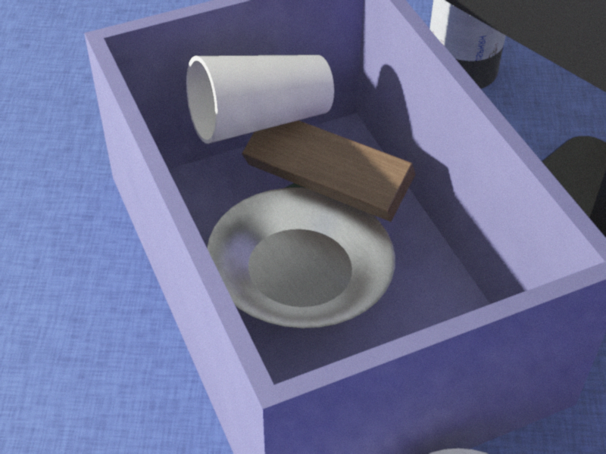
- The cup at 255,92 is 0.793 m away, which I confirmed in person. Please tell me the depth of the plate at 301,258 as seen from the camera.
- The camera is 0.814 m from the plate at 301,258.
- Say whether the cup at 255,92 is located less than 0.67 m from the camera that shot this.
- Nope
